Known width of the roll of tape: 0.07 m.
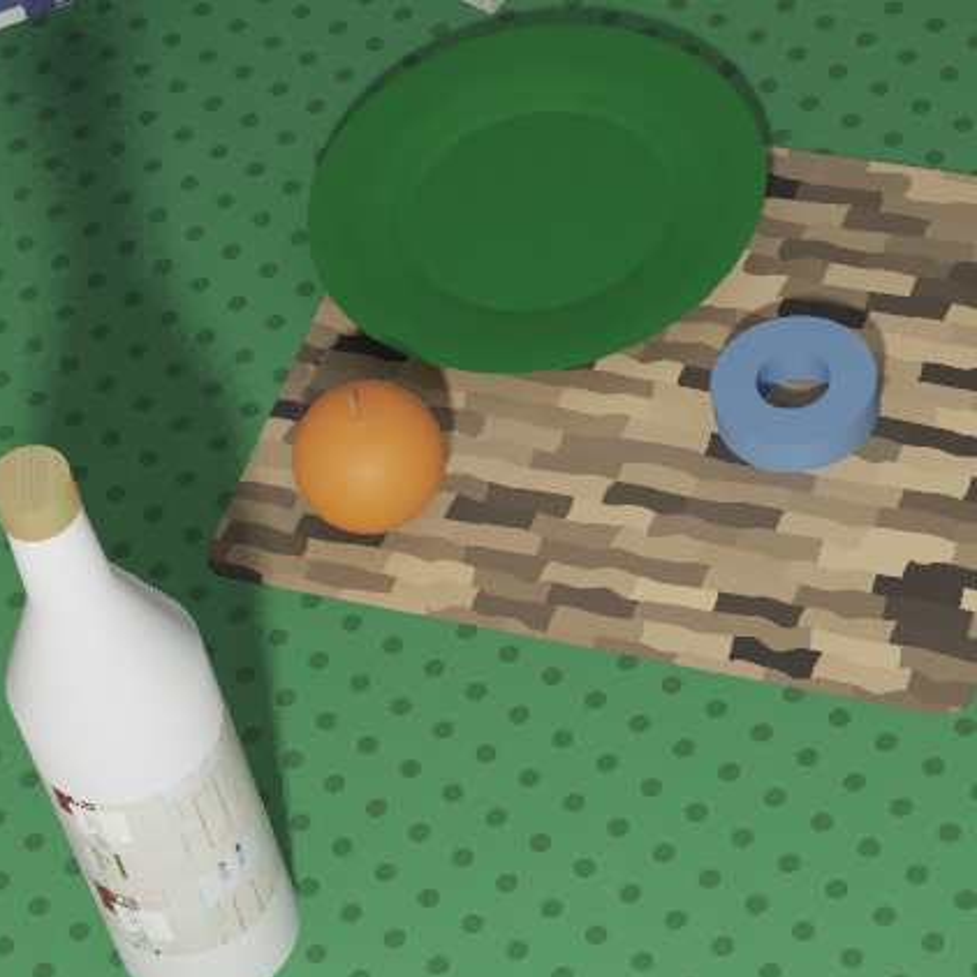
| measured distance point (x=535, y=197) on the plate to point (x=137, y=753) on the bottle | 0.46 m |
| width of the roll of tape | 0.07 m |
